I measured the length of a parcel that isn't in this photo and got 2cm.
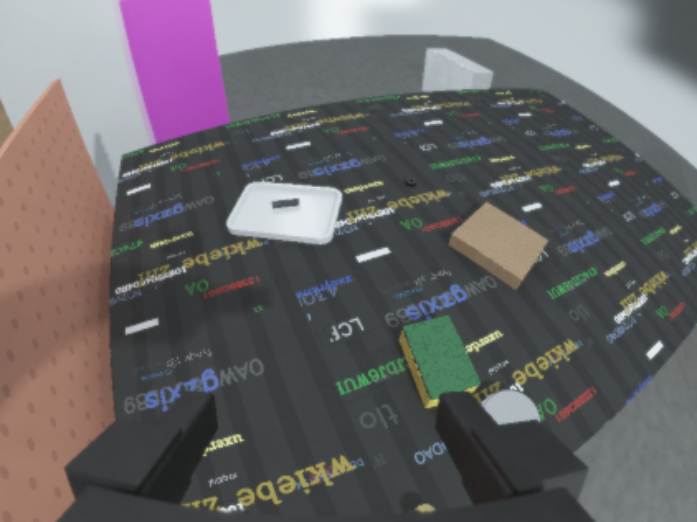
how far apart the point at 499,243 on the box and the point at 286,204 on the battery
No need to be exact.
Roughly 38cm.
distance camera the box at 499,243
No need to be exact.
Roughly 58cm.
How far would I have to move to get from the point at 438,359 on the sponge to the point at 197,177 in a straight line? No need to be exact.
Roughly 61cm.
